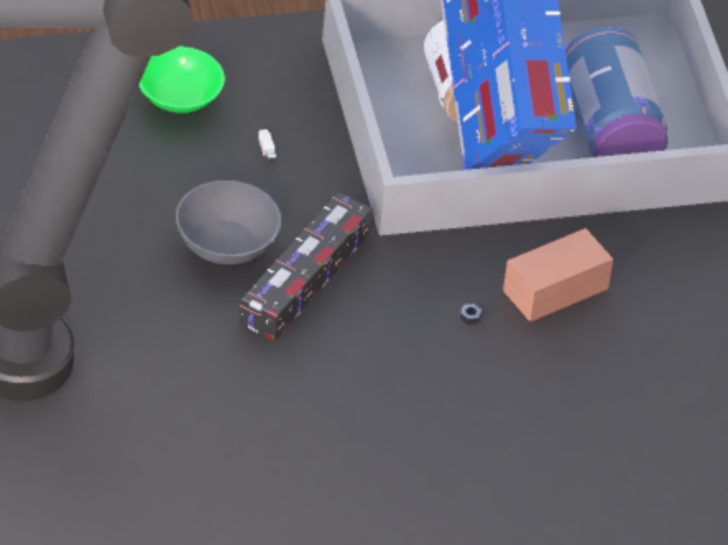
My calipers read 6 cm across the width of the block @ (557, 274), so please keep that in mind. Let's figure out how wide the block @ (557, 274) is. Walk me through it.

True span ≈ 6.0 cm (given)
There's nothing to calculate: the width is 6.0 cm.
